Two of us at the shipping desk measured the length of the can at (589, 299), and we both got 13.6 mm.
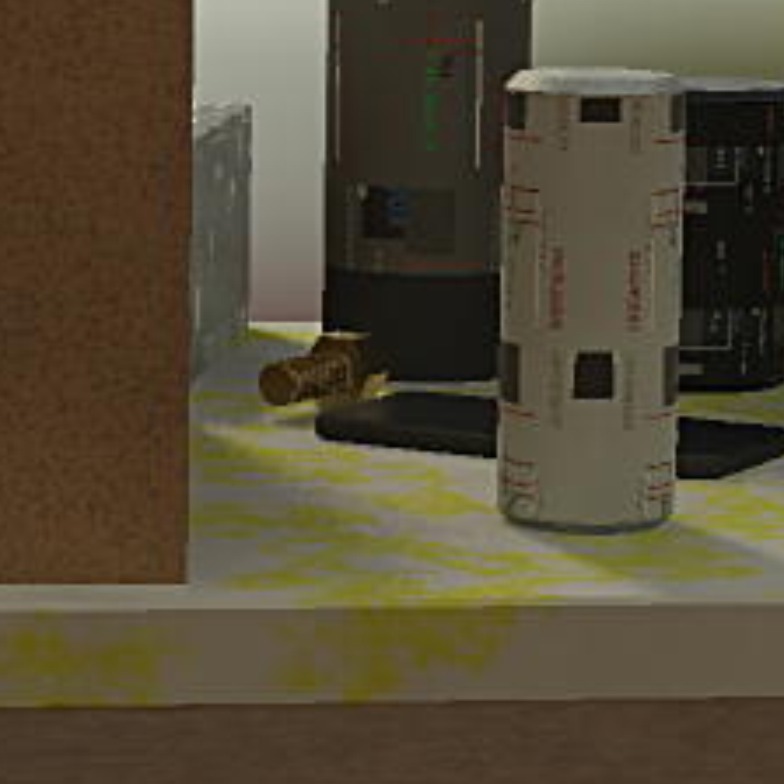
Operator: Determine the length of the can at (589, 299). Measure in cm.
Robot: 13.6 mm can't be right. It looks like about 13.6 cm.
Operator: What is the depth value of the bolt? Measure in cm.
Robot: Its depth is about 139.1 cm.
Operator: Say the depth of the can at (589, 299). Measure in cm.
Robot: Estimated at 116.5 cm.
